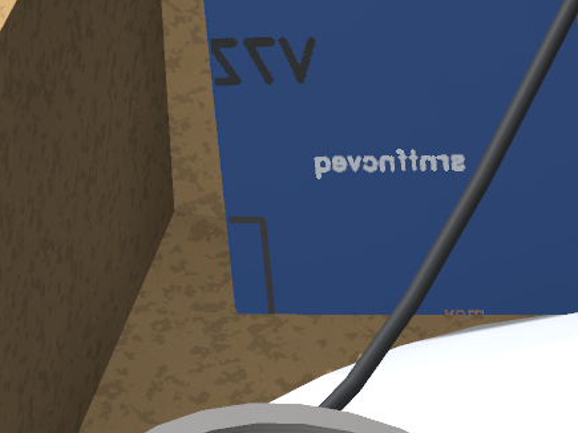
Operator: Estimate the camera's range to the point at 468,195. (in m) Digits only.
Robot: 0.505
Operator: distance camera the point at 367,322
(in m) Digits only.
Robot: 0.666
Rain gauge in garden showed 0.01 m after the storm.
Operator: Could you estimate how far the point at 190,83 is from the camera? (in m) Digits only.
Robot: 0.671
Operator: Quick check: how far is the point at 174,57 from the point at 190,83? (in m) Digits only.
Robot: 0.007
